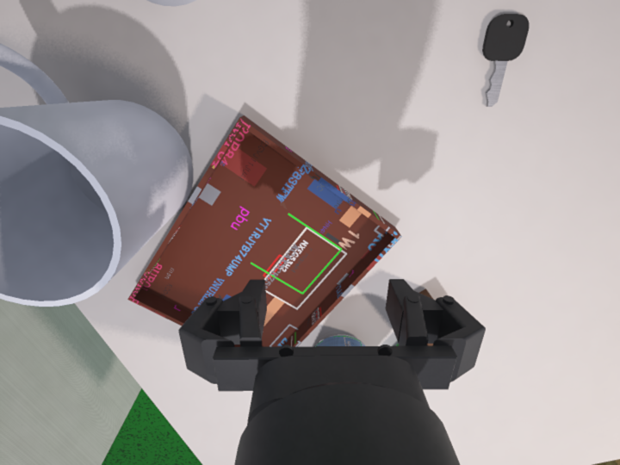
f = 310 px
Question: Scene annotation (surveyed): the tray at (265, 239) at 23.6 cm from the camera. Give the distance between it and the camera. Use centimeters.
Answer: 23.6 cm

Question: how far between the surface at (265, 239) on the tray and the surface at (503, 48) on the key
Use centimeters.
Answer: 19.5 cm

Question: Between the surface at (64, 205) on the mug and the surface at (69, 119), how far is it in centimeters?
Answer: 9.1 cm

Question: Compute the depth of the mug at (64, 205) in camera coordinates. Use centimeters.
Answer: 19.7 cm

